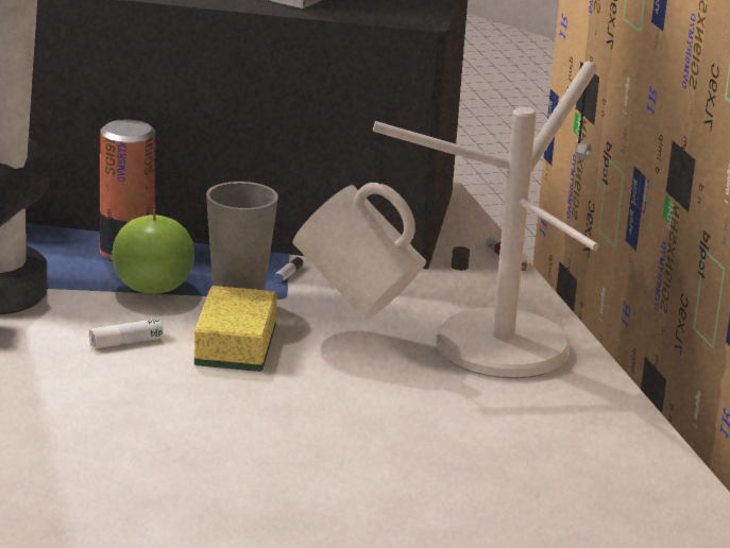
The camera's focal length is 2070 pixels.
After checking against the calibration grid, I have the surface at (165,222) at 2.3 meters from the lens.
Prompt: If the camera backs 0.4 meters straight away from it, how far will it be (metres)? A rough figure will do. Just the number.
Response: 2.7

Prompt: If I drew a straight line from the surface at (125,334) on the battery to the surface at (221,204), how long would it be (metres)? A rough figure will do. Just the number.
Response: 0.2

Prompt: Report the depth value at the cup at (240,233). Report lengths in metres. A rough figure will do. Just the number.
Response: 2.2

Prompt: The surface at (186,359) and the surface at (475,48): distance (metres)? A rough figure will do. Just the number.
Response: 4.4

